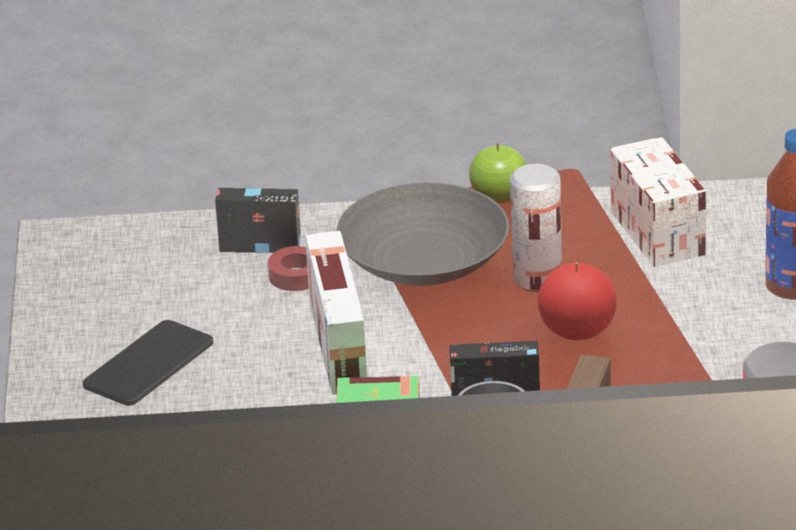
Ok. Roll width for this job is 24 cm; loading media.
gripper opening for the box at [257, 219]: 9 cm.
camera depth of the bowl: 412 cm.
